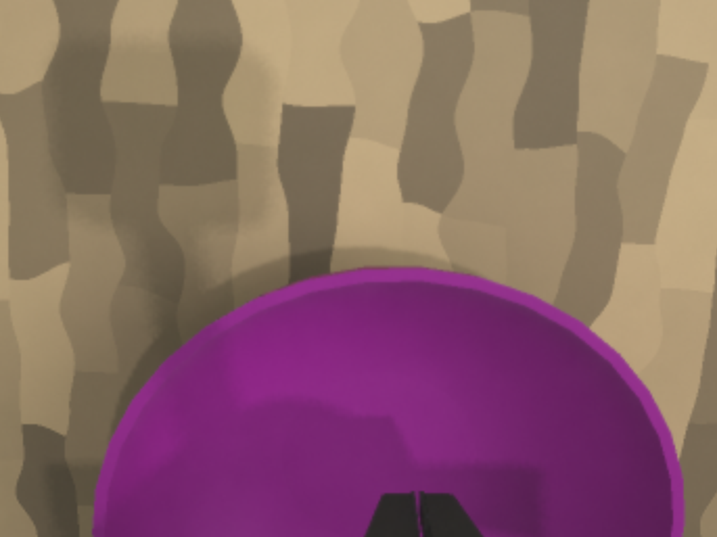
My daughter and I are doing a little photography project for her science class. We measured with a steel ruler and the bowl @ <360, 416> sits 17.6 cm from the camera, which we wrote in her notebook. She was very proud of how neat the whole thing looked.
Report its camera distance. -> 17.6 cm
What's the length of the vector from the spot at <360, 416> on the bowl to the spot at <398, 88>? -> about 7.8 cm
